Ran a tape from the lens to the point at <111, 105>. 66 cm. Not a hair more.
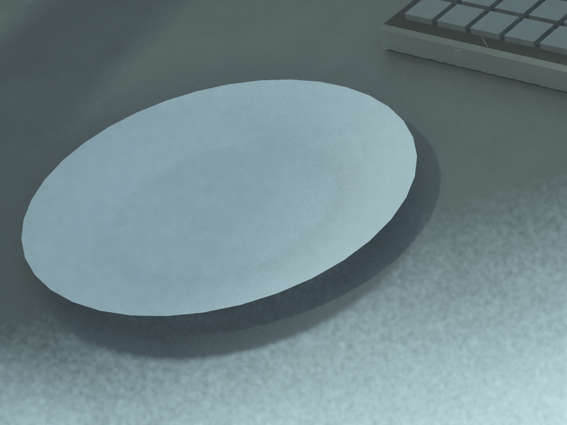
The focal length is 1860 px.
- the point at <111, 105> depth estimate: 66 cm
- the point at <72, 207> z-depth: 59 cm
